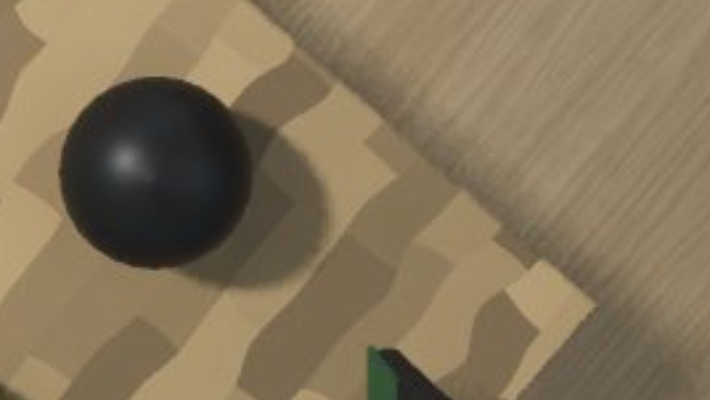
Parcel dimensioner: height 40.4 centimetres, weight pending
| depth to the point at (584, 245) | 108.8 centimetres |
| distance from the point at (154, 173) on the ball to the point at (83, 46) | 8.3 centimetres |
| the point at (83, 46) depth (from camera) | 28.9 centimetres |
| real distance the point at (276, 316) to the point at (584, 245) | 82.5 centimetres |
